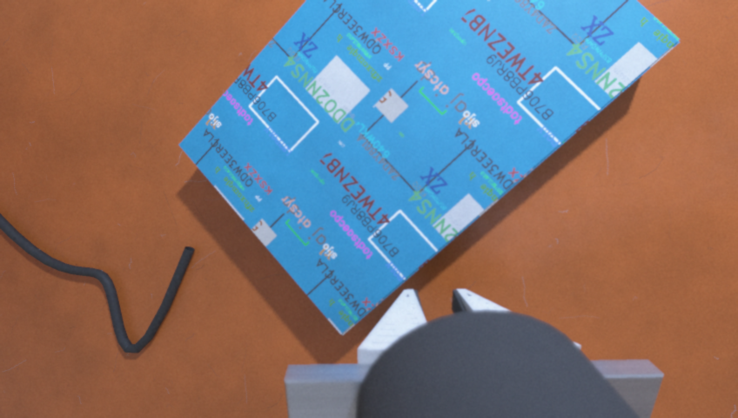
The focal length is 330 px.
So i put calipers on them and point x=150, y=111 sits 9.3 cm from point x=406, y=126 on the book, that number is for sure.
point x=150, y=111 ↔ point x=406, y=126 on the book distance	9.3 cm.
